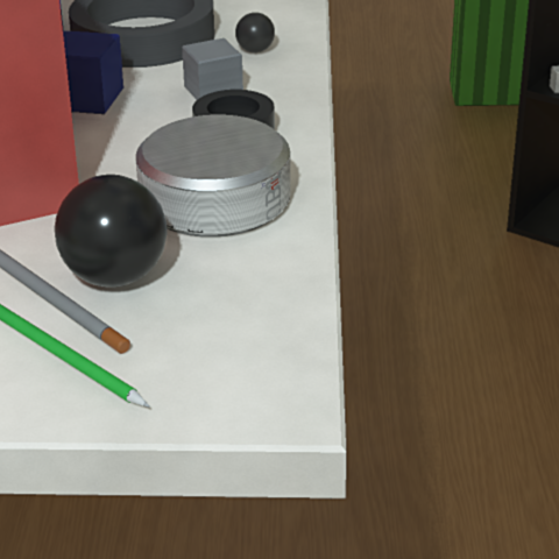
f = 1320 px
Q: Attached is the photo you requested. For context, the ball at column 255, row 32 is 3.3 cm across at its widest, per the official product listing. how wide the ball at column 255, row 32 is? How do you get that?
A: Actual size ≈ 3.3 cm (given)
So the width is 3.3 cm.
